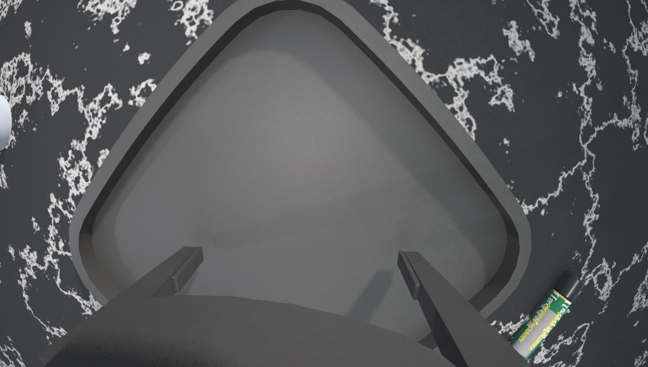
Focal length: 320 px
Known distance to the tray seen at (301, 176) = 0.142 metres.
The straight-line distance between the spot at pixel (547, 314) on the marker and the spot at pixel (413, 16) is 0.181 metres.
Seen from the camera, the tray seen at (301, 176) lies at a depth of 0.142 metres.
